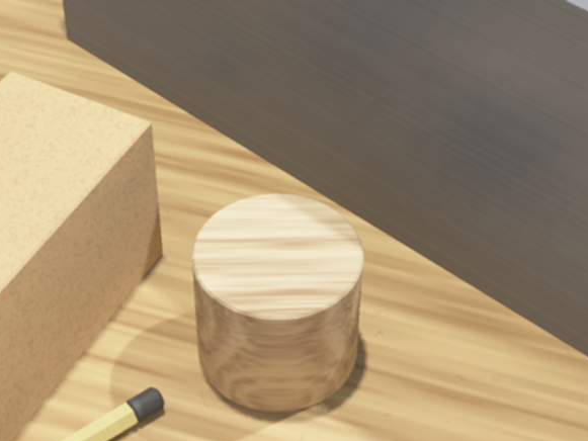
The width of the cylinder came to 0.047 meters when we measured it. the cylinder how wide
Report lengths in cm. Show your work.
Actual size = 4.7 cm (from the question)
Answer: 4.7 cm
